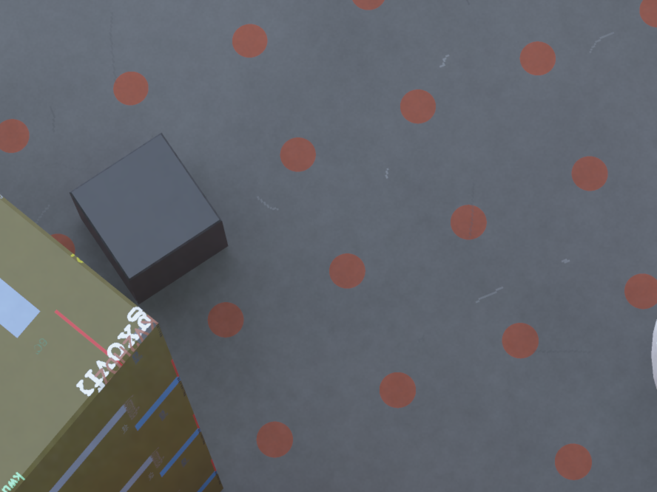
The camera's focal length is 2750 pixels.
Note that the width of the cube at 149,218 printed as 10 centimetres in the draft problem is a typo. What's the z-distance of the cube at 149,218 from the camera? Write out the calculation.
Physical size ≈ 2.9 cm
Endpoints: (102, 250), (198, 186)
Size in the image = √((198 − 102)² + (250 − 186)²) = 115 px
Distance = focal length × physical size / size in the image = 2750 × 2.9 / 115 = 69.3 cm
